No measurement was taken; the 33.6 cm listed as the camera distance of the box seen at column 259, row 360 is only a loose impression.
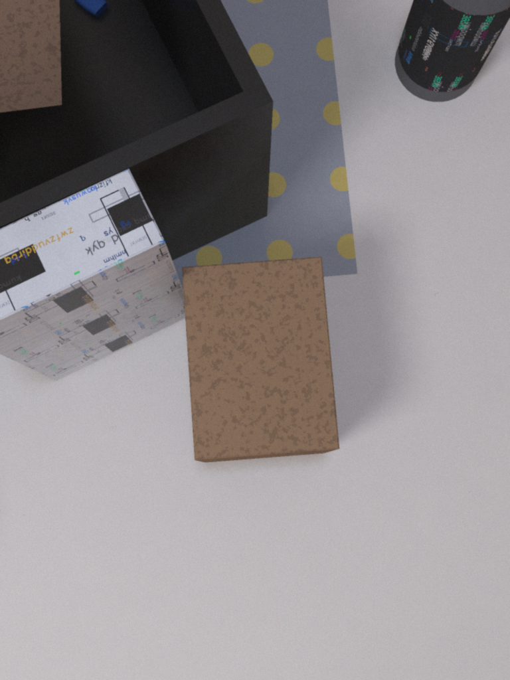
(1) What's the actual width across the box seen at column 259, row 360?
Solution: Around 7.3 cm, I'd say.
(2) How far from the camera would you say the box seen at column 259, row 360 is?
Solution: Around 43.2 cm.
